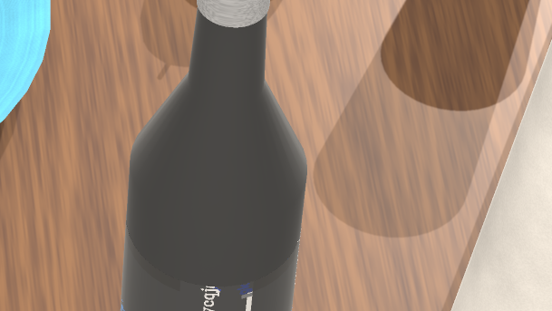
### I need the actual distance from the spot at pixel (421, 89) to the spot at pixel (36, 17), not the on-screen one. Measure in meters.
0.2

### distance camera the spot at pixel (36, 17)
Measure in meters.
1.86

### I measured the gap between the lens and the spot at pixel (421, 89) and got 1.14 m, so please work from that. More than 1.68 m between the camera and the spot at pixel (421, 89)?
no

